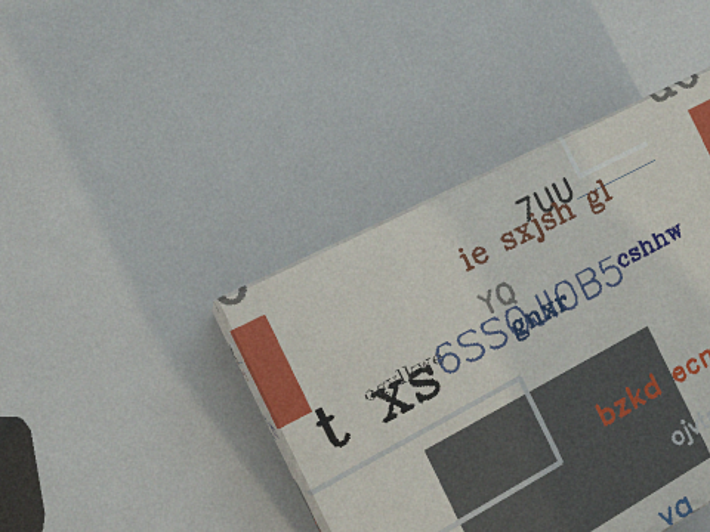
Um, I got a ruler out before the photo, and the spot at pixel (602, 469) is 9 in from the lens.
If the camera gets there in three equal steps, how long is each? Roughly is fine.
3 in
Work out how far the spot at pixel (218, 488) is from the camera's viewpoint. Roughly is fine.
11 in
